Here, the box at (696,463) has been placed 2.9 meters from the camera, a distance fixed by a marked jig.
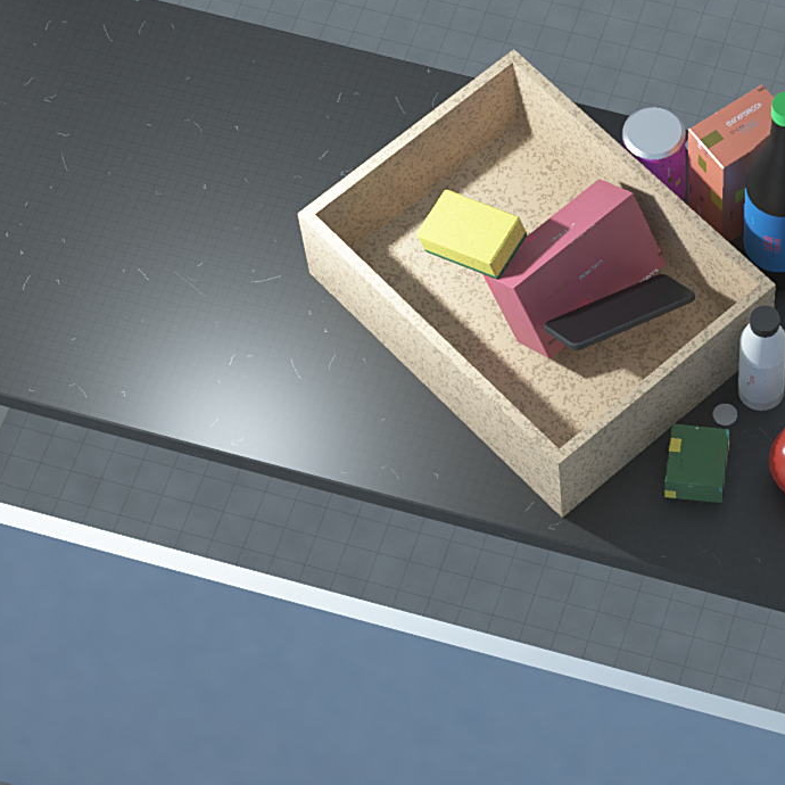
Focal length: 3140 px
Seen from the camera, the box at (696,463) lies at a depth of 2.9 meters.
